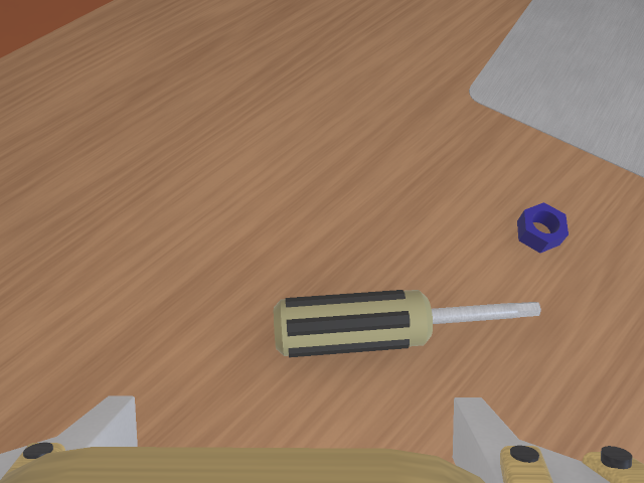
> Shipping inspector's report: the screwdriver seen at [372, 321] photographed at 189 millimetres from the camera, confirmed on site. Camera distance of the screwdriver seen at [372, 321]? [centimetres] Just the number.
18.9
